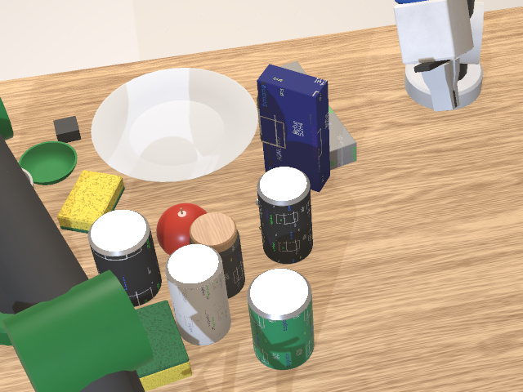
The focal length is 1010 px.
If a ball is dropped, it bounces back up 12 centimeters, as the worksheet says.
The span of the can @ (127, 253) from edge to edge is 7 centimeters.
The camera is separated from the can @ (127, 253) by 120 centimeters.
